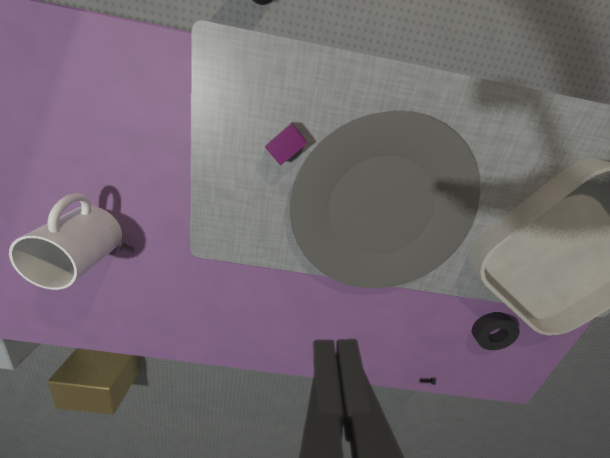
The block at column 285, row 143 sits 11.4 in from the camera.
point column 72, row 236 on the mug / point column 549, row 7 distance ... 42.1 in
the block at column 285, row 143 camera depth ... 11.4 in
